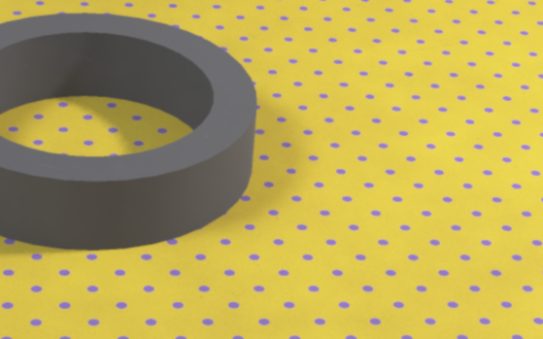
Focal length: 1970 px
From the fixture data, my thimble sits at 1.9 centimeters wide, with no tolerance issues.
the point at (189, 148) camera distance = 58.4 centimeters
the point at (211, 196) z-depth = 58.9 centimeters
